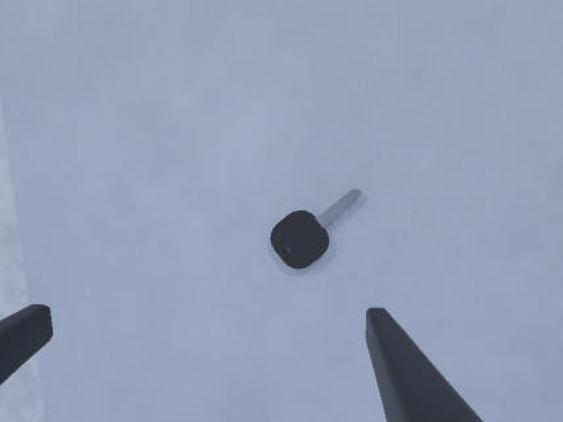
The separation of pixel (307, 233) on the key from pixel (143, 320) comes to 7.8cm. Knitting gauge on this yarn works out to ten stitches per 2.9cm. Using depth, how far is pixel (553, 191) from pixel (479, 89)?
4.1cm
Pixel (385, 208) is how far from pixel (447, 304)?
It comes to 4.1cm.
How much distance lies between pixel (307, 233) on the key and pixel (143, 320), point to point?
The answer is 7.8cm.
